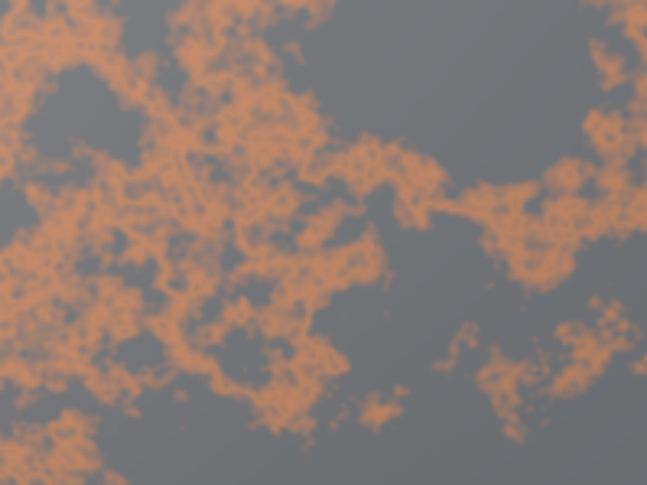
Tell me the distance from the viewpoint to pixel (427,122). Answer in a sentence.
Pixel (427,122) sits 185 mm from the camera.

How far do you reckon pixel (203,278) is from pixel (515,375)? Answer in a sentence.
As the crow flies, pixel (203,278) to pixel (515,375) is 50 mm.

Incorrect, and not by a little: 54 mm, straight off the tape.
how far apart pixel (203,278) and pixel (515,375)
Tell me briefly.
Straight-line distance, pixel (203,278) to pixel (515,375): 54 mm.

